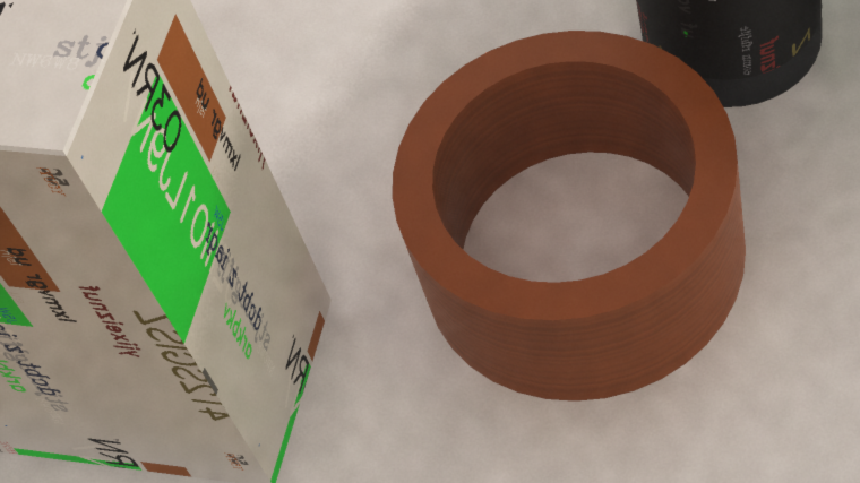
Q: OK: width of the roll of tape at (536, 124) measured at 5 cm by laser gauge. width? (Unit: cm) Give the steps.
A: Real size ≈ 5.0 cm, as given
So the width is 5.0 cm.
